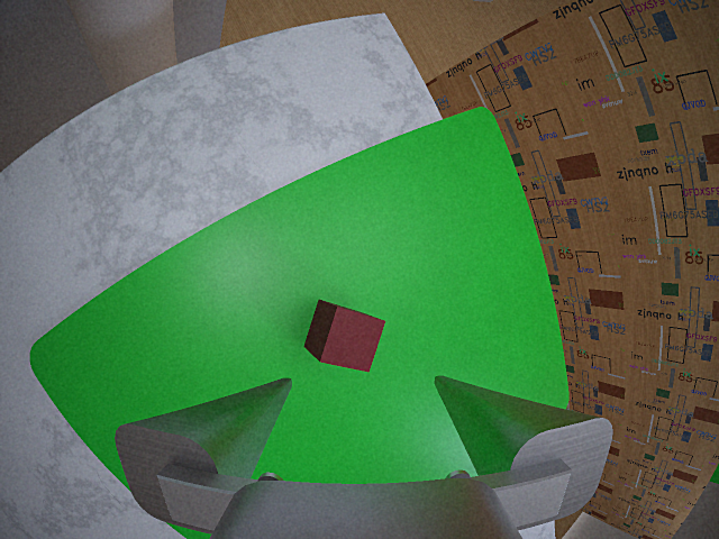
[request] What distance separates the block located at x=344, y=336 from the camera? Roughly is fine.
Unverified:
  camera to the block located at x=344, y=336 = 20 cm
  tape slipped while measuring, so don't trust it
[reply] 17 cm.
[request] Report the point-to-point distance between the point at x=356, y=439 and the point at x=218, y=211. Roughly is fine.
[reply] 18 cm.
